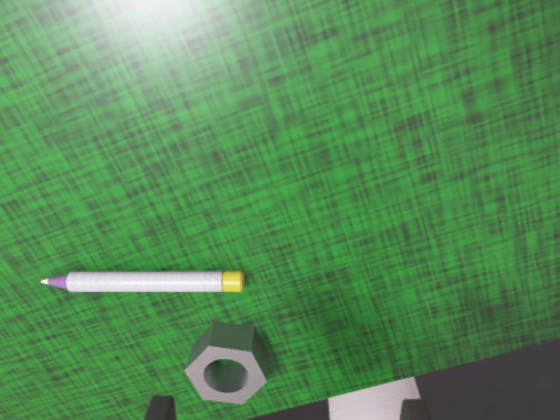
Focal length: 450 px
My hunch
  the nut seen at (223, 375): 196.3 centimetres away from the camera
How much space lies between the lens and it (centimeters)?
25.9 centimetres
